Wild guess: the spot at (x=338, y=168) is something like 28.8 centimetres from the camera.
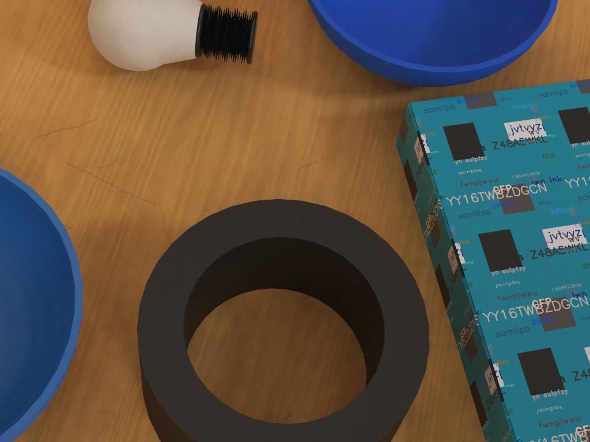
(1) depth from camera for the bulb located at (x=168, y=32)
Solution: 49.3 centimetres
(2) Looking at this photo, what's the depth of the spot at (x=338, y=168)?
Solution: 50.7 centimetres
